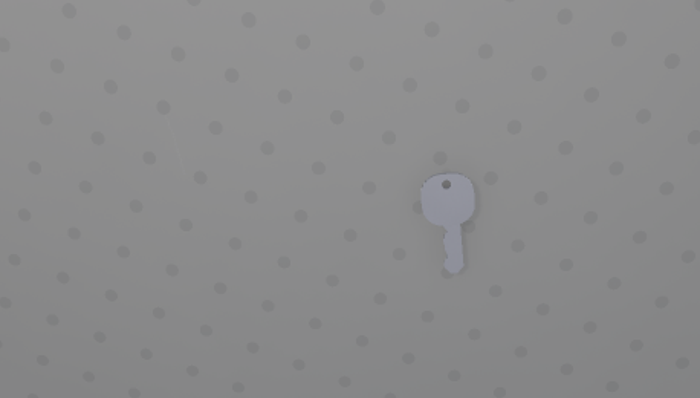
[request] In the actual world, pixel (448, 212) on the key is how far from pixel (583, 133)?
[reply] 6.5 centimeters
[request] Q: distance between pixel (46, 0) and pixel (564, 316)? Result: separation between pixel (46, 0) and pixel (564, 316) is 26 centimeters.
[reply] 26 centimeters
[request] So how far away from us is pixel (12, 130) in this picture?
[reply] 29.3 centimeters
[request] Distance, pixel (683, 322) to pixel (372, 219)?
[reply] 14.9 centimeters
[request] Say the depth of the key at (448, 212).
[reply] 28.1 centimeters
